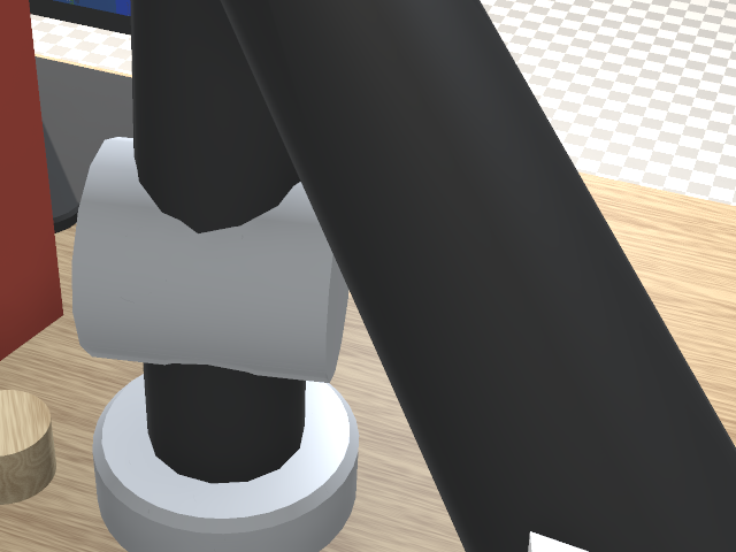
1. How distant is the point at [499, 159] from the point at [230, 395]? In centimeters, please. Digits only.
22.4
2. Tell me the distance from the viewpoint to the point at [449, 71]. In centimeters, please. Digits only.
32.7
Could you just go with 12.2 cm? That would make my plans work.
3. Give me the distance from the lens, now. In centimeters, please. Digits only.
32.7
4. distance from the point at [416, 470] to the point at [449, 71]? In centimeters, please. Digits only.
30.1
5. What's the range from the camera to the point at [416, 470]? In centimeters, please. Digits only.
59.7
